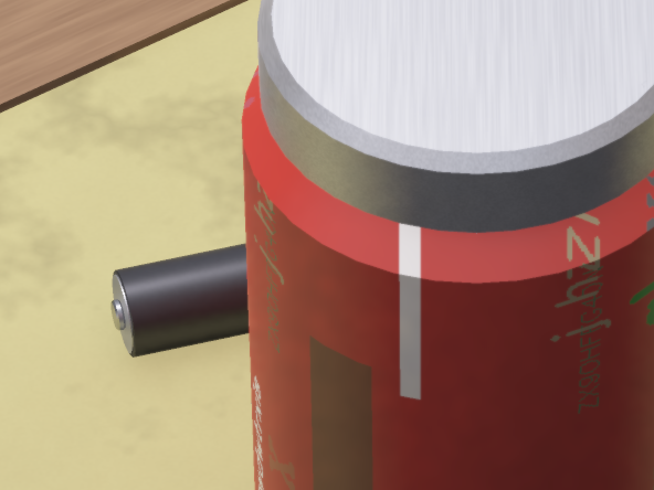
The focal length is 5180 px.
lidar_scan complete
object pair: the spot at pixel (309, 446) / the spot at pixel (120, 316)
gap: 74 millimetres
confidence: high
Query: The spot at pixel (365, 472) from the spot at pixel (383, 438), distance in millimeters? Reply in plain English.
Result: 8 millimetres
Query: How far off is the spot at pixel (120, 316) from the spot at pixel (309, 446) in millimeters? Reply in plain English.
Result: That's given as 74 millimetres.
